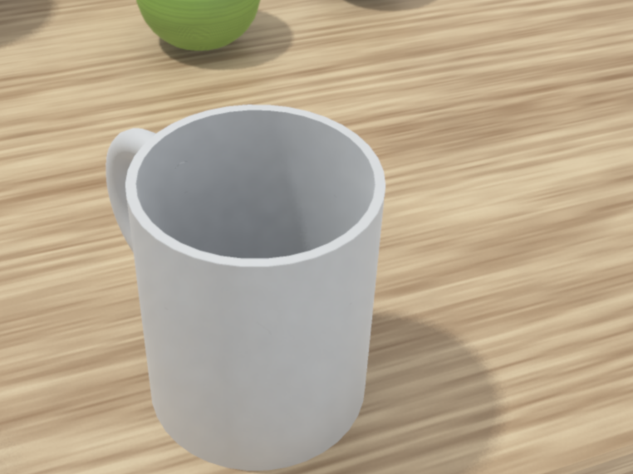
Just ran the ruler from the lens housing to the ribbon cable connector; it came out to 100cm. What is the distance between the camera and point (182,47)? 49.4cm
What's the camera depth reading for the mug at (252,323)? 26.9cm
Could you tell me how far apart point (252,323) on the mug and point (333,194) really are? 6.7cm
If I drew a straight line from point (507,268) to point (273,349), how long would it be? 14.6cm
